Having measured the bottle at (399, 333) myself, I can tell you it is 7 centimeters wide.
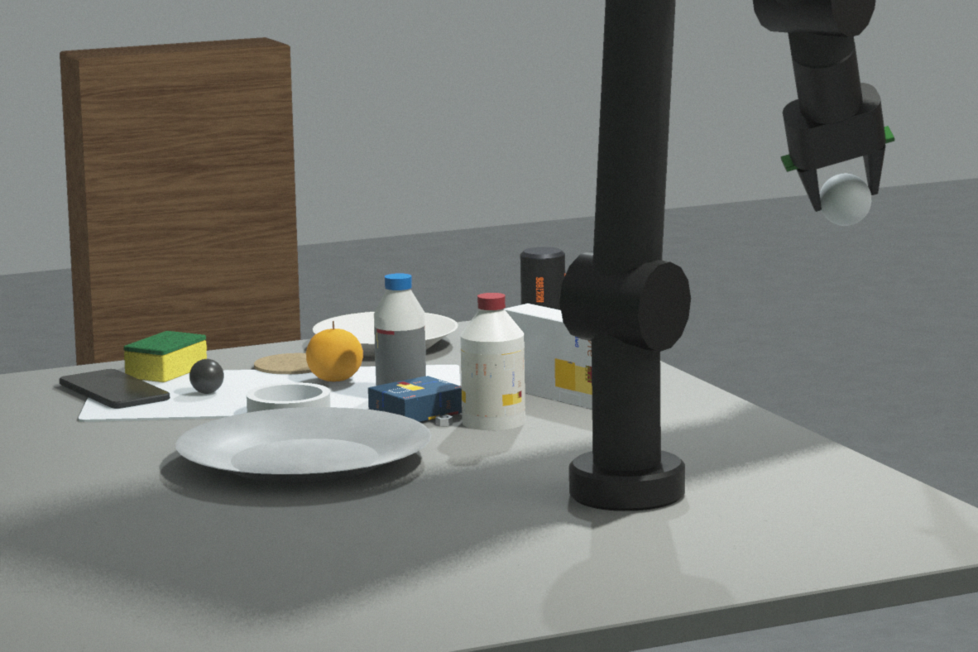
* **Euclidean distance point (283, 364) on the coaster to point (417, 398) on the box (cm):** 39
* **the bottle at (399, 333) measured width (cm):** 7
